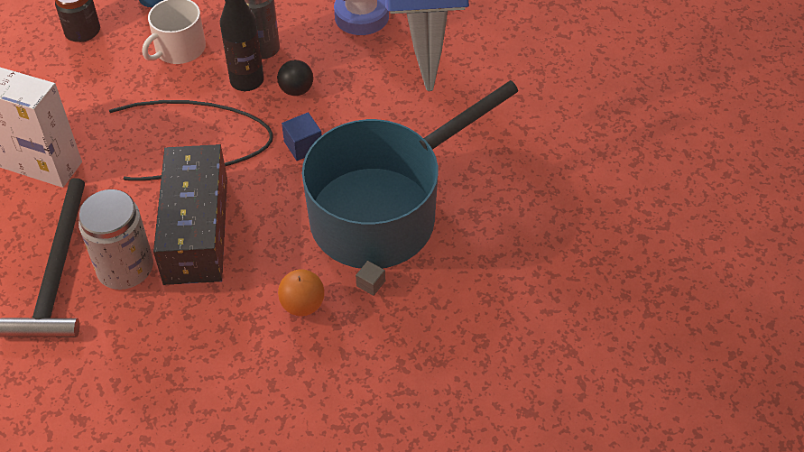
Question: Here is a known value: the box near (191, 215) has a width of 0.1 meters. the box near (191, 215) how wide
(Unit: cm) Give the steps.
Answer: True size = 10.0 cm (your figure)
So the width is 10.0 cm.
